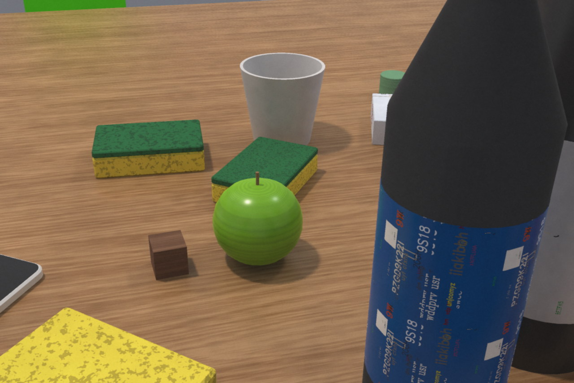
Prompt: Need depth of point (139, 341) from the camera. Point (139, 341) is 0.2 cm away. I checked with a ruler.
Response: I think there's been a mix-up: it looks like 36.8 cm, not 0.2 cm.

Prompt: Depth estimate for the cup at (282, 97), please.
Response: Estimated at 64.6 cm.

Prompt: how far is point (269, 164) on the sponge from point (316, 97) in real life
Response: That's roughly 11.1 cm.

